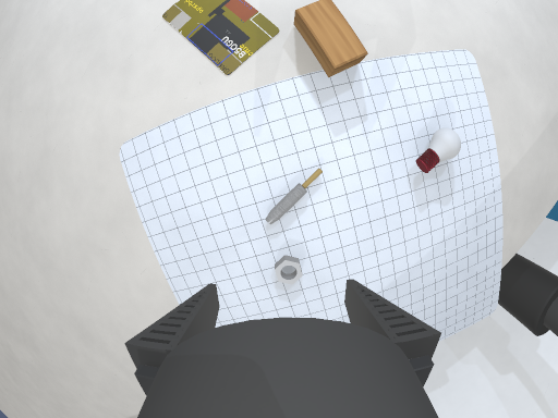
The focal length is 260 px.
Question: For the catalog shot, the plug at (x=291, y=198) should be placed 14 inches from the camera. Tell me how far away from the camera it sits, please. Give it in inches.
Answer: 7 inches

